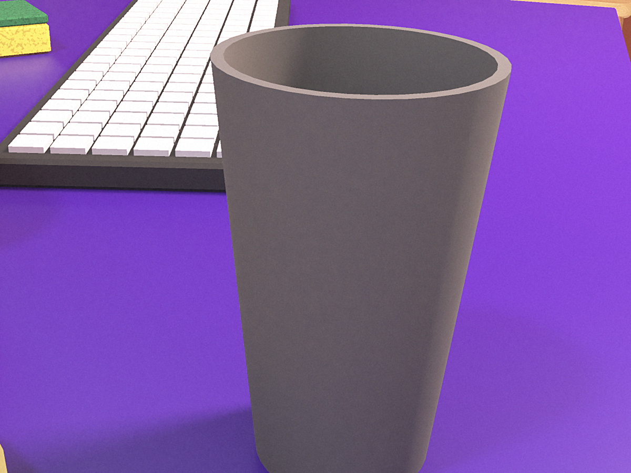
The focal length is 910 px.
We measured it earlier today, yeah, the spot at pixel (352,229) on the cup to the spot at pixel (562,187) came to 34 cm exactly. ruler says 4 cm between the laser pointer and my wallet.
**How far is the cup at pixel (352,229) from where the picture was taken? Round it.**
25 cm

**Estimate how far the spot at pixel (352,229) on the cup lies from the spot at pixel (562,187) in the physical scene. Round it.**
34 cm

